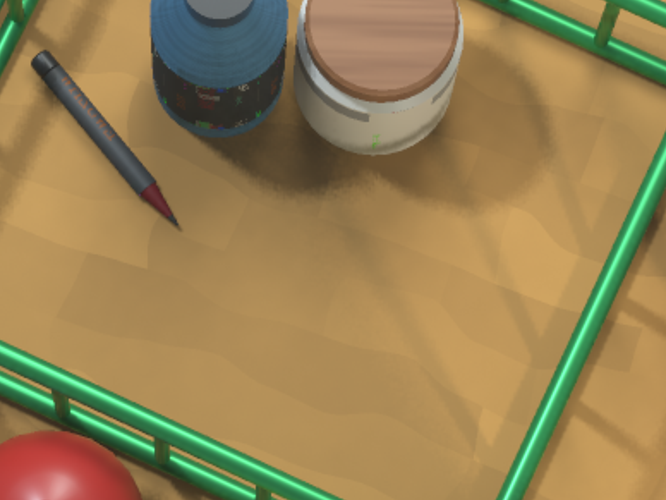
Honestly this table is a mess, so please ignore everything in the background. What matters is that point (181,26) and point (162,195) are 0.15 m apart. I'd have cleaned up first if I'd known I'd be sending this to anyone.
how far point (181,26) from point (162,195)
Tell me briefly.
0.15 m
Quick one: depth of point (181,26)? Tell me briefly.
The depth is 2.03 m.
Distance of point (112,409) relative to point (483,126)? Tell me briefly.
0.3 m
